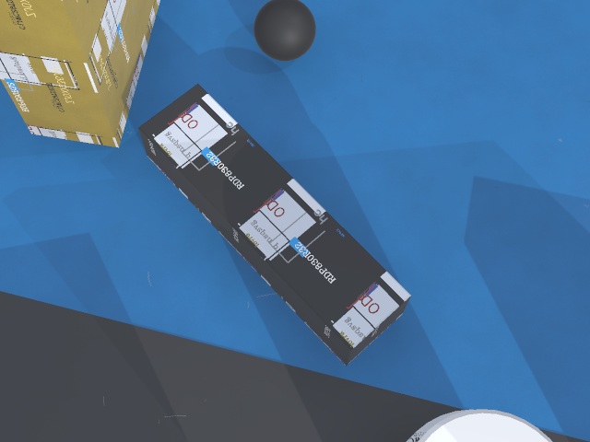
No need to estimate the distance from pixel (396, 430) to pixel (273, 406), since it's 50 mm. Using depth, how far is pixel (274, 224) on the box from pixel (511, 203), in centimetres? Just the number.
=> 11.1
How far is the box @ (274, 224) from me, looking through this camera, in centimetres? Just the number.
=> 33.5
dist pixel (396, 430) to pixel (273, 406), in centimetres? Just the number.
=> 5
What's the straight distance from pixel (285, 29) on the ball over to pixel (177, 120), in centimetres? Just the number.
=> 6.6
